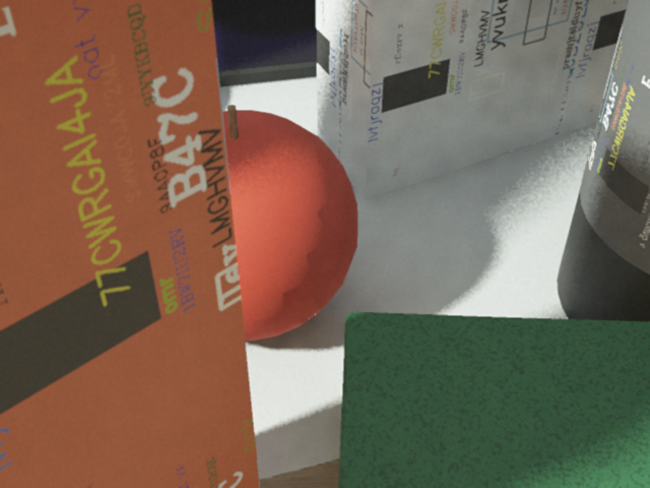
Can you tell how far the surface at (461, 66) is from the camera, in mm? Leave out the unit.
304

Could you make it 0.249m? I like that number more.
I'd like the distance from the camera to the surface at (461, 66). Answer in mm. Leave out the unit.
304

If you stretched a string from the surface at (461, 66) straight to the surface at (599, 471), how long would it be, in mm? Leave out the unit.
160

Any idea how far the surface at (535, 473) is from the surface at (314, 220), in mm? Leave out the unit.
89

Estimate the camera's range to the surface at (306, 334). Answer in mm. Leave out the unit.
276

